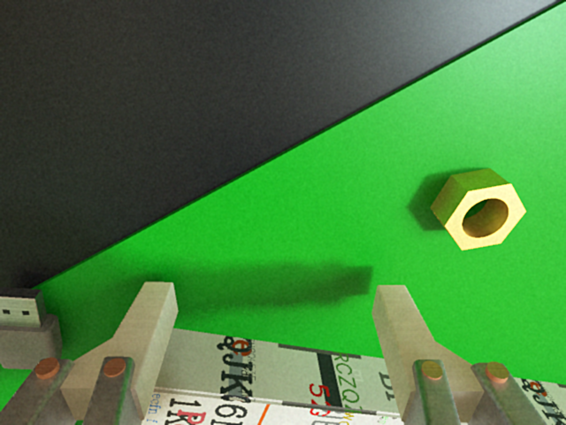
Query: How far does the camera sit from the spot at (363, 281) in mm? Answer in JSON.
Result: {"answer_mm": 125}
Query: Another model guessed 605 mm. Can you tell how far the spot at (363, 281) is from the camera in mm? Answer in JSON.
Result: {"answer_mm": 125}
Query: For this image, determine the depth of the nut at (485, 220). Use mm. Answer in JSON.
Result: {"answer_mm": 111}
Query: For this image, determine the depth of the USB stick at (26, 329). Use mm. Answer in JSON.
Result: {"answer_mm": 115}
